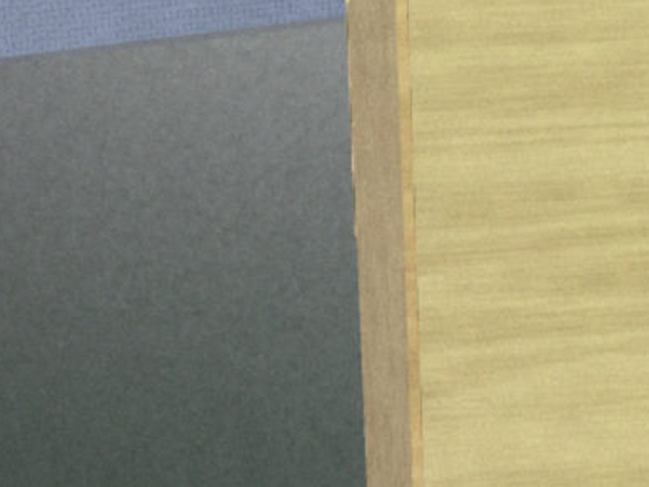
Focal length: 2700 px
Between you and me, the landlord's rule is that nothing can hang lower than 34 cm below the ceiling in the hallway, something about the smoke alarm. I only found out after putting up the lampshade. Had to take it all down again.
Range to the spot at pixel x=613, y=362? Around 96.9 cm
